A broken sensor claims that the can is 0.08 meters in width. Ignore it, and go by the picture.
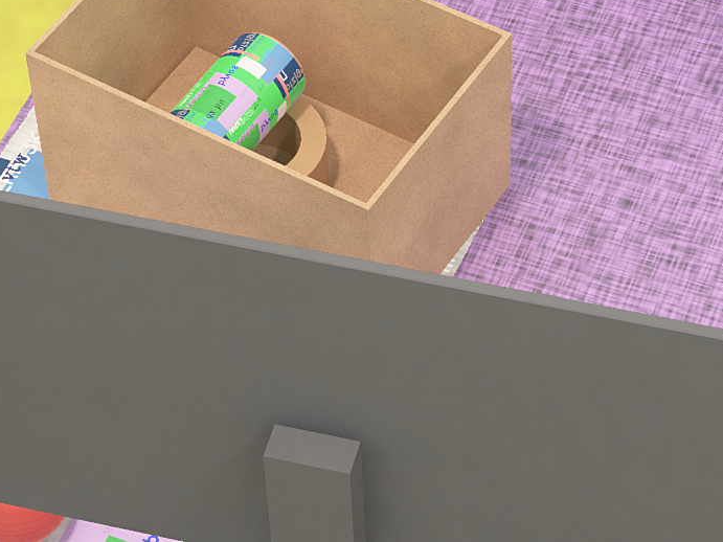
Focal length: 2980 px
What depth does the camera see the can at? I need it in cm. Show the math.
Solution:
True size ~ 6.4 cm
Opposite edges: (212, 66), (275, 123)
Size in pixels = sqrt((275 - 212)**2 + (123 - 66)**2) = 85 px
Distance = focal length * true size / size in pixels = 2980 * 6.4 / 85 = 224.4 cm
